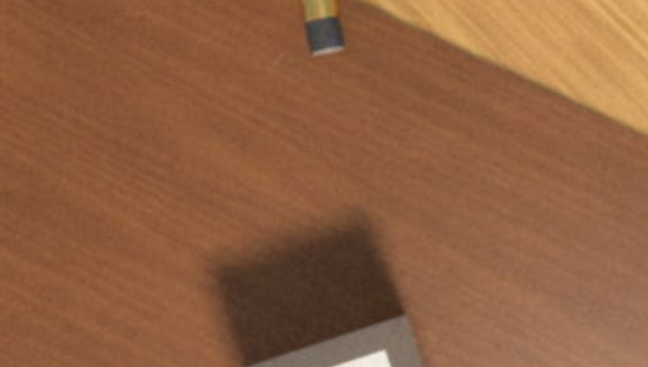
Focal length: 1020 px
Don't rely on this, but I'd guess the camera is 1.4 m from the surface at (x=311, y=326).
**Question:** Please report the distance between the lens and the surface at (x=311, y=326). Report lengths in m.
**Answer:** about 0.32 m

